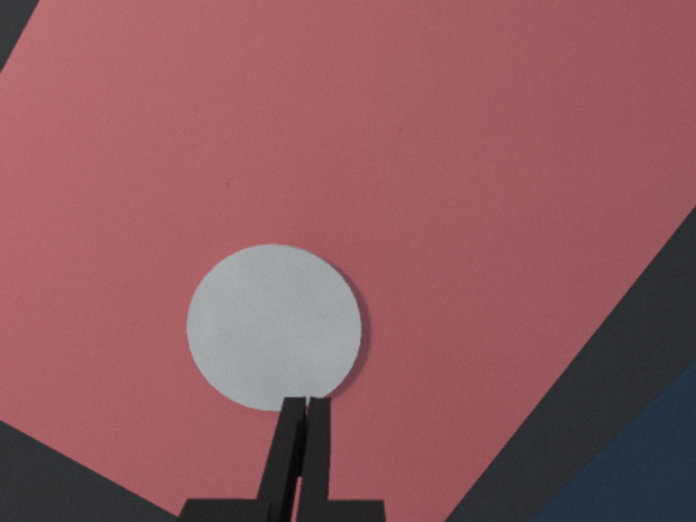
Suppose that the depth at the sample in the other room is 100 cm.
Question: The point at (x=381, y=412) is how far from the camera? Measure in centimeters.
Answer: 25.4 centimetres.

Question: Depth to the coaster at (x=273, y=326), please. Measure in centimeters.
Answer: 23.9 centimetres.

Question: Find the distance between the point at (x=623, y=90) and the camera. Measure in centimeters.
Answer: 22.7 centimetres.

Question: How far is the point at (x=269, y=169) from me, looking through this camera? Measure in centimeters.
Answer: 22.8 centimetres.

